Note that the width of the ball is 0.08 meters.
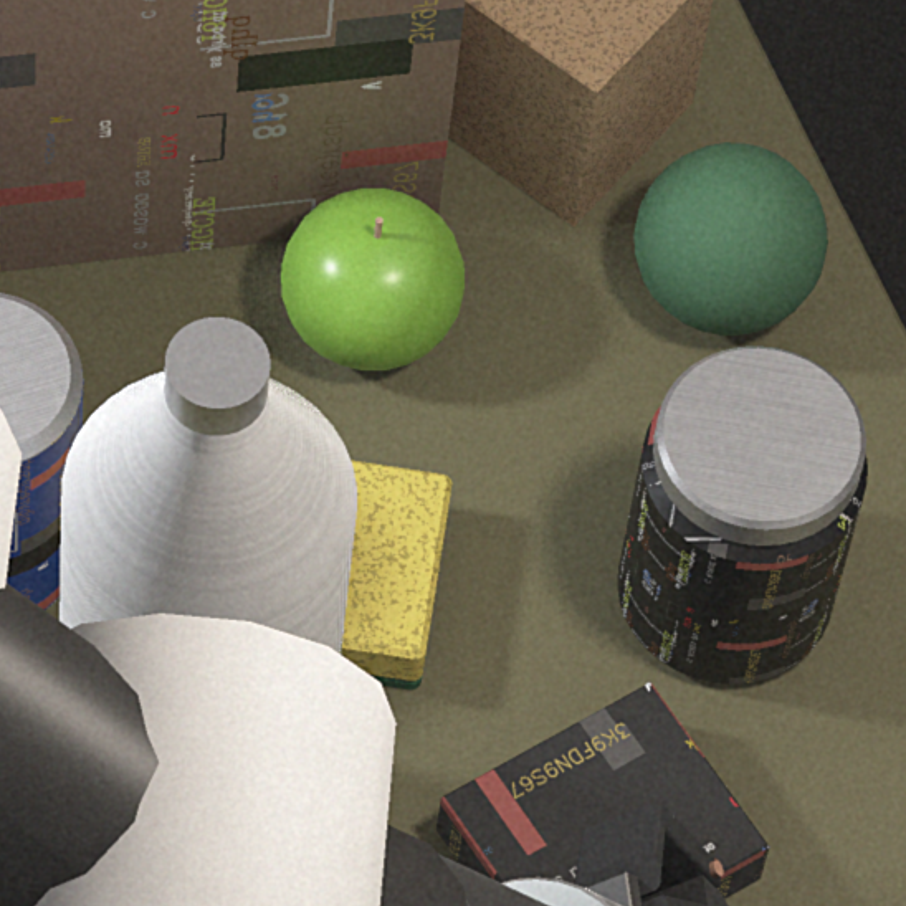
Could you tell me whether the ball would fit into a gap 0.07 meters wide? no
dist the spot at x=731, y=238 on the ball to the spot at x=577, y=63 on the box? 0.1 meters
